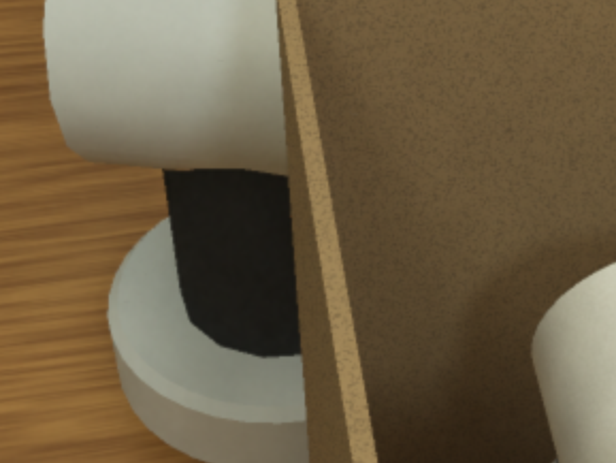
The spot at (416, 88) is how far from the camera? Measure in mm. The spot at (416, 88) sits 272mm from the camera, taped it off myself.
272mm
